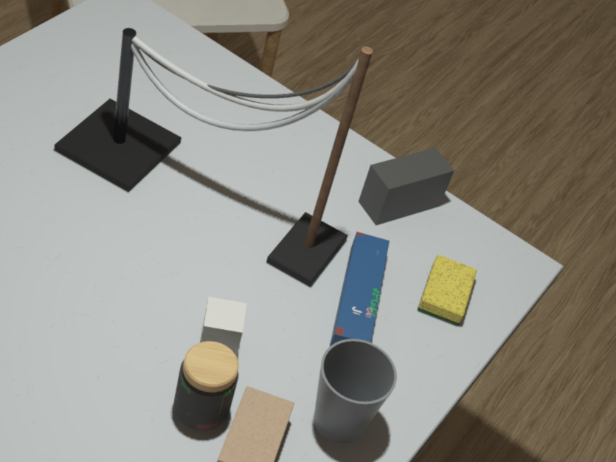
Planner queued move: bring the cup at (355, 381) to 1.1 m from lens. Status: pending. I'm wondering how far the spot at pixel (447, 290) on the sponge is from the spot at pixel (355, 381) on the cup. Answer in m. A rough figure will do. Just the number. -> 0.2
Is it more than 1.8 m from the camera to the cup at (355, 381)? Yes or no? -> no
